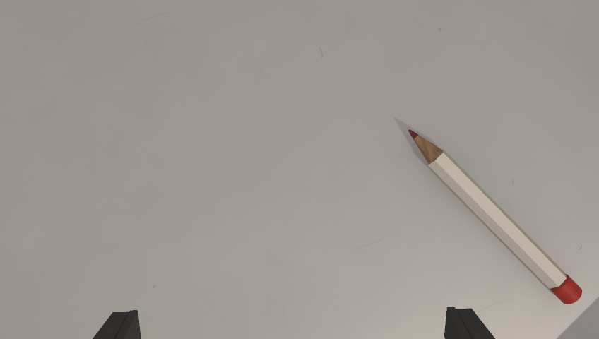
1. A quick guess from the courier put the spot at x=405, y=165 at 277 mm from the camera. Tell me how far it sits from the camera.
251 mm.
